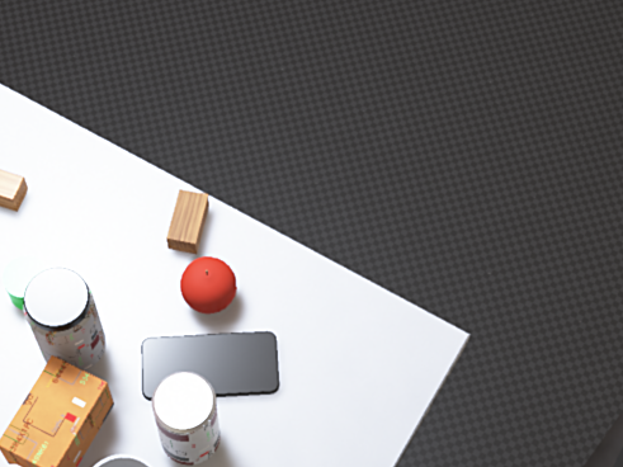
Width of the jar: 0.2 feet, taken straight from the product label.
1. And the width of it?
0.2 feet
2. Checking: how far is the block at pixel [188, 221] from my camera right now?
Depth: 4.6 feet.
